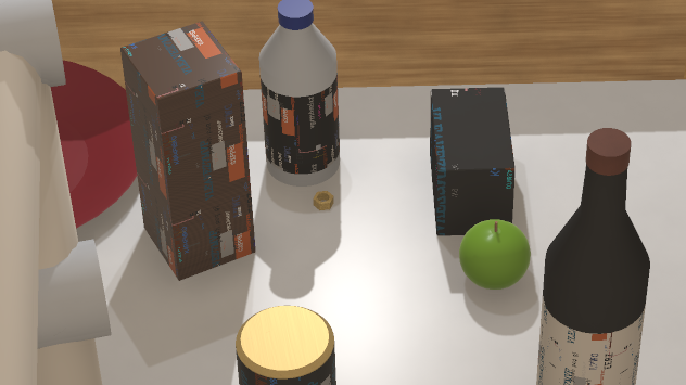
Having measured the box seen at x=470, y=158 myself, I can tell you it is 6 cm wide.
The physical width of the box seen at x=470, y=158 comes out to 6 cm.
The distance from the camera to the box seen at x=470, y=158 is 141 cm.
